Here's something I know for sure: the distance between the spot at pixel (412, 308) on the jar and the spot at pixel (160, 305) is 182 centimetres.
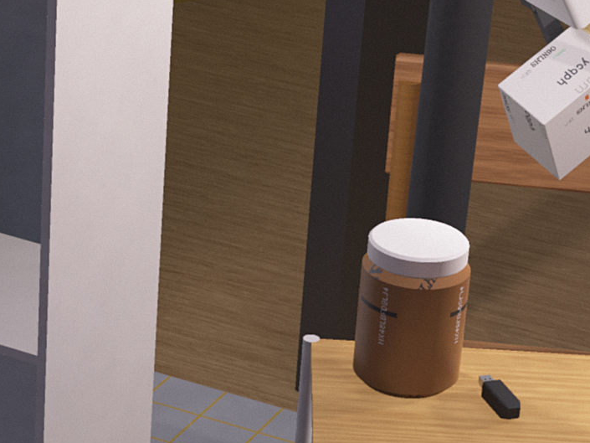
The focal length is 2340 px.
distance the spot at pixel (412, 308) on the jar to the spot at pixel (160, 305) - 182 centimetres.
